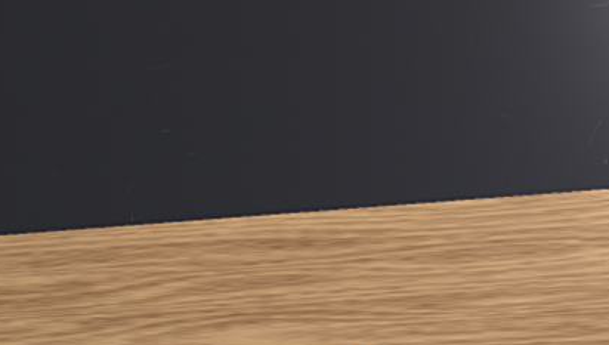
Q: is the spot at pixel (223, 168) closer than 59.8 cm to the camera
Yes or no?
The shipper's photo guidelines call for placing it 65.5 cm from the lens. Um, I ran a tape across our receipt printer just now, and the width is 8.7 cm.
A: yes
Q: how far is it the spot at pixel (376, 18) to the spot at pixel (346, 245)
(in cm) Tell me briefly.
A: Somewhere around 12 cm.
